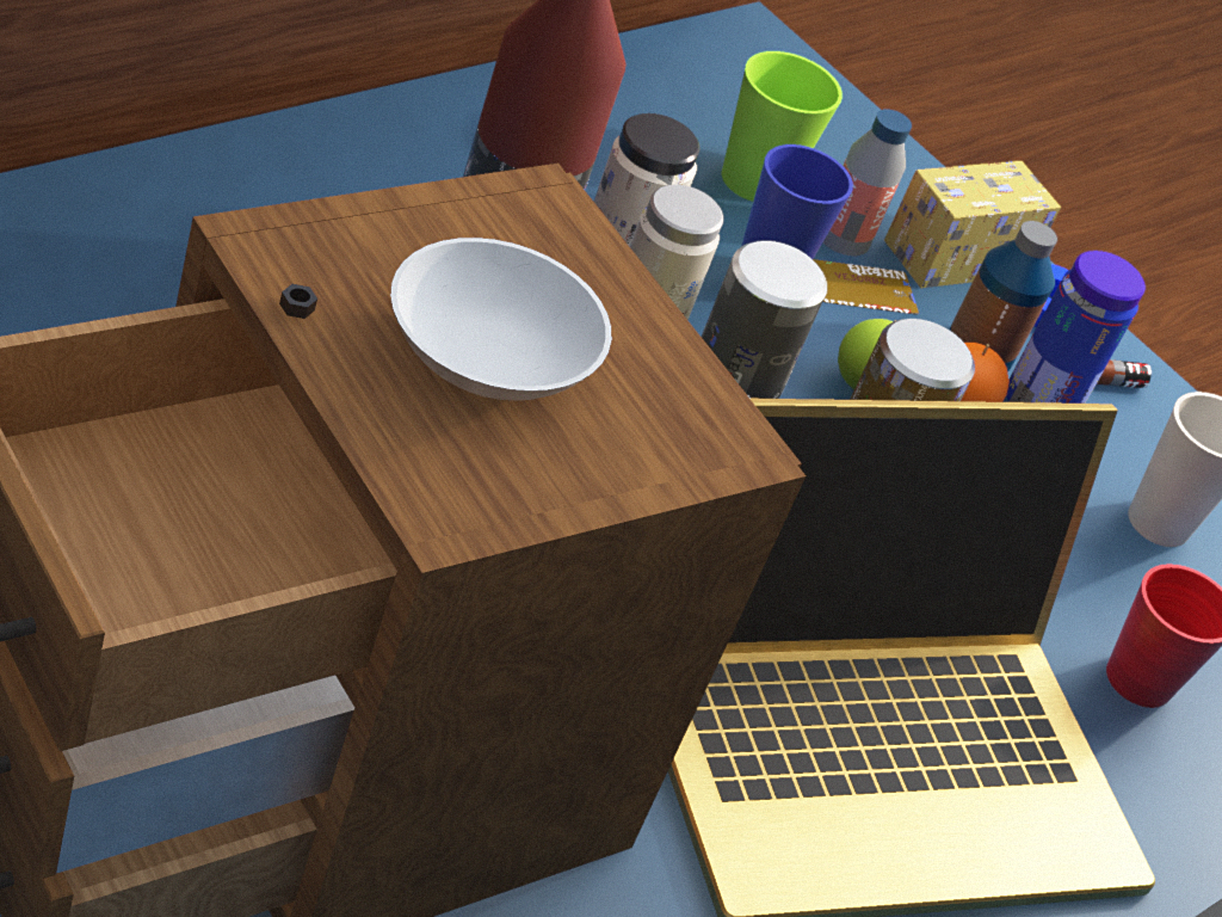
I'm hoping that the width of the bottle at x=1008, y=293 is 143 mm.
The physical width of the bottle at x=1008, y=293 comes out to 57 mm.
